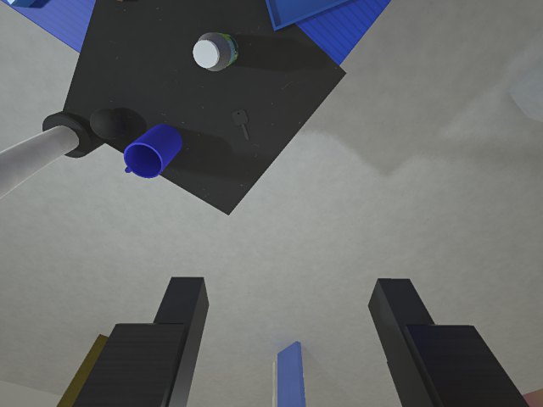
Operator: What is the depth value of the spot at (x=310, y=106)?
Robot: The z-distance from the camera to the spot at (x=310, y=106) is 0.493 m.
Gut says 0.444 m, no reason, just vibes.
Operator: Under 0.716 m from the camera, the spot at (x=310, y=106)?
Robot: Yes.
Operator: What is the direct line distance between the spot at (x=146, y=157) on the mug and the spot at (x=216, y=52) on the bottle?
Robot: The segment joining the spot at (x=146, y=157) on the mug and the spot at (x=216, y=52) on the bottle has a length of 0.273 m.
